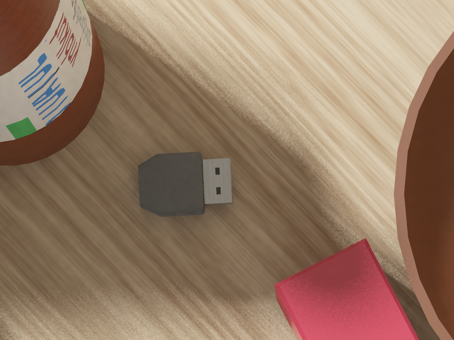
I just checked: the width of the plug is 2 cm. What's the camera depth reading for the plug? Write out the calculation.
Actual size = 2.0 cm (your figure)
Endpoints: (183, 152), (187, 215)
Size in pixels = √((187 - 183)² + (215 - 152)²) = 63 px
Focal length ≈ 2100 px
Distance from the camera = focal length × actual size / size in pixels = 2100 × 2.0 / 63 = 66.7 cm
